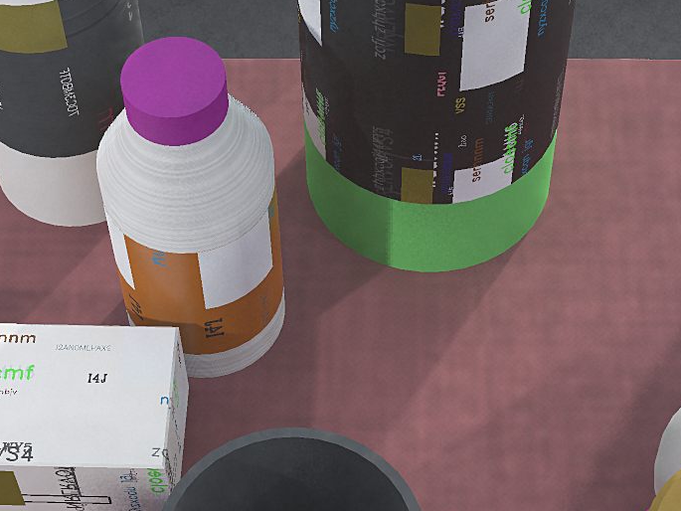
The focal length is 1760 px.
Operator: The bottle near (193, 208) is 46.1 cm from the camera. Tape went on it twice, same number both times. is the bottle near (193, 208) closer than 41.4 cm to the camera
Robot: no
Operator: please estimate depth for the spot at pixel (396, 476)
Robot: That's 41.6 cm.
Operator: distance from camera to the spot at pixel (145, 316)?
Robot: The camera is 50.8 cm from the spot at pixel (145, 316).
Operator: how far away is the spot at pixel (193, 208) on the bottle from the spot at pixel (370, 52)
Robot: 6.3 cm
